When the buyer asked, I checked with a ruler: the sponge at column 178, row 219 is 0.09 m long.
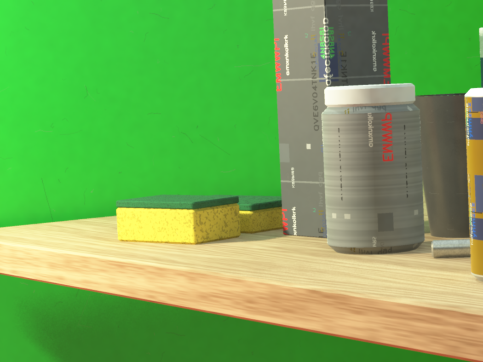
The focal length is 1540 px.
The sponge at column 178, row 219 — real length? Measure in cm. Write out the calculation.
Real size = 9.0 cm (your figure)
So the length is 9.0 cm.
